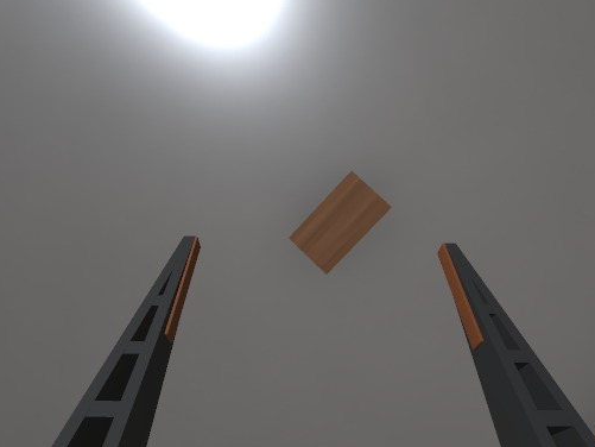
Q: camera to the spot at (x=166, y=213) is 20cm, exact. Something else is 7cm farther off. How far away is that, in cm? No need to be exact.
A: 27
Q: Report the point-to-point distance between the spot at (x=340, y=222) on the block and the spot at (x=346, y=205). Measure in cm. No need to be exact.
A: 1
